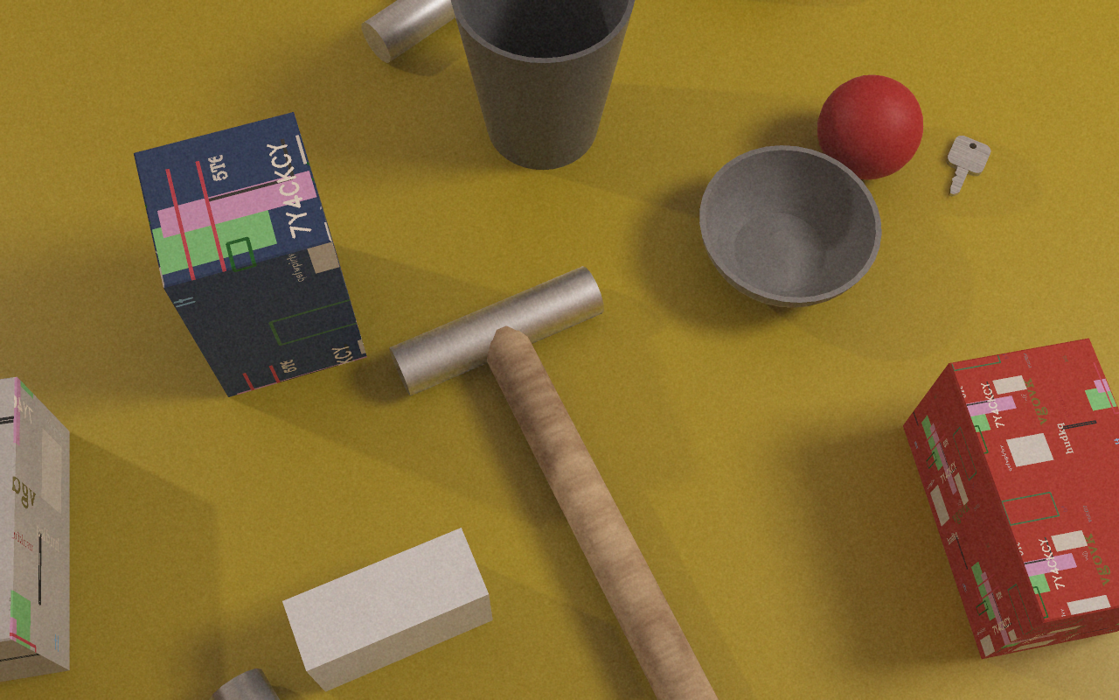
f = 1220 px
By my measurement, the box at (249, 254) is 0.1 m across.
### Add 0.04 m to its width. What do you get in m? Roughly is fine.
0.14

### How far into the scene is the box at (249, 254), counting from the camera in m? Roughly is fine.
0.71

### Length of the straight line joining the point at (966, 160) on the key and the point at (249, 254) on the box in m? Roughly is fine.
0.55

